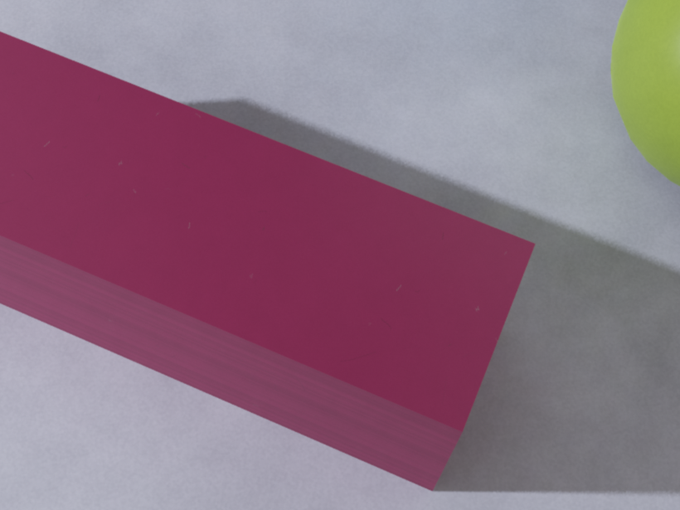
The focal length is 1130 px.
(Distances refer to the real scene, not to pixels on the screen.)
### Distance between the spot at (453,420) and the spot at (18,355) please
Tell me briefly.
Roughly 10.3 cm in a straight line.

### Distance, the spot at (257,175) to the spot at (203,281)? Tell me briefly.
Approximately 2.8 cm.

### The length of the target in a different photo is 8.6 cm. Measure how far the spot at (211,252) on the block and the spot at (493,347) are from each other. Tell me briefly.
Looks like 6.1 cm.

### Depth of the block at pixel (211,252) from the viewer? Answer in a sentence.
The block at pixel (211,252) sits about 23.4 cm away.

